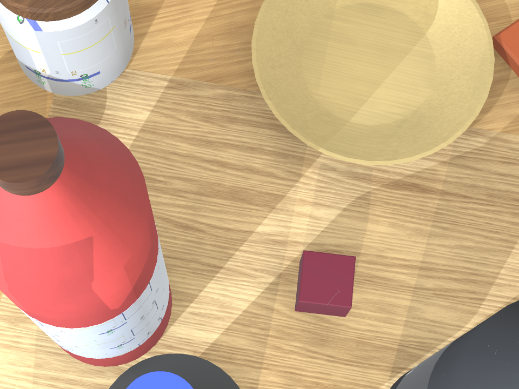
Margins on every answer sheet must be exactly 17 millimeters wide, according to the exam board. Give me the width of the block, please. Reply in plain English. It measures about 37 millimeters.
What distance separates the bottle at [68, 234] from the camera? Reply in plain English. It's 405 millimeters away.
